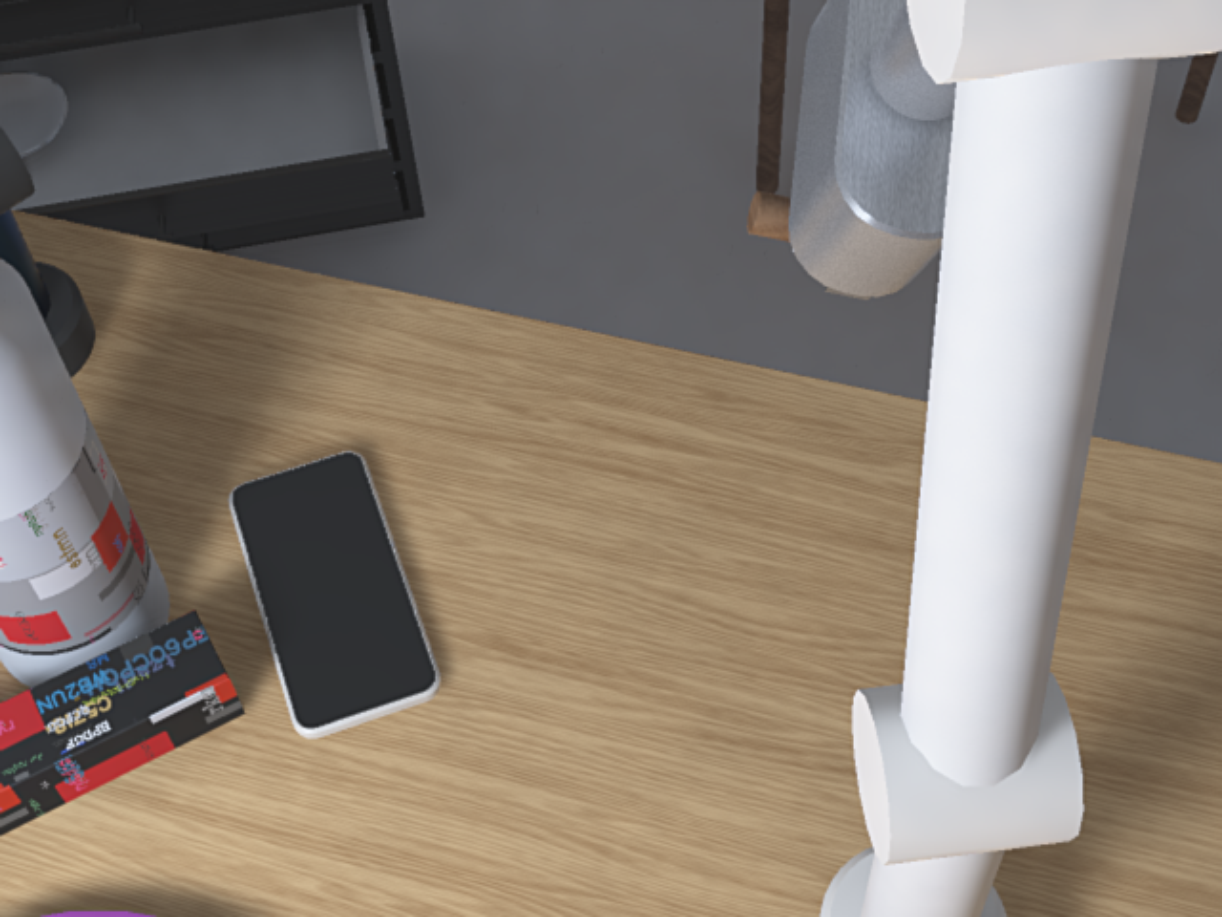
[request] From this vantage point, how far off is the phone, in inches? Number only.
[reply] 35.8
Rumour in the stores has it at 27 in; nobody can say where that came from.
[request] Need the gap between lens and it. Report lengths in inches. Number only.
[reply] 35.8
